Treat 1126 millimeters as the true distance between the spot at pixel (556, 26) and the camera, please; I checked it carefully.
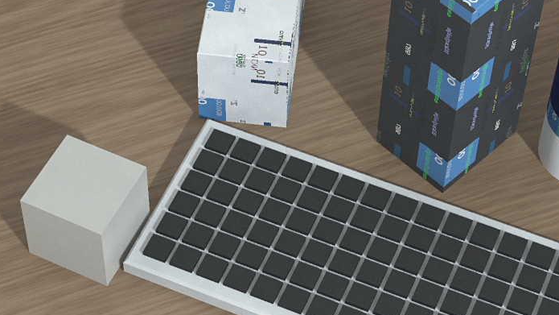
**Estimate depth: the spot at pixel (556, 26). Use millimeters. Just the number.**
1126

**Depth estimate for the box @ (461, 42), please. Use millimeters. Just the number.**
925

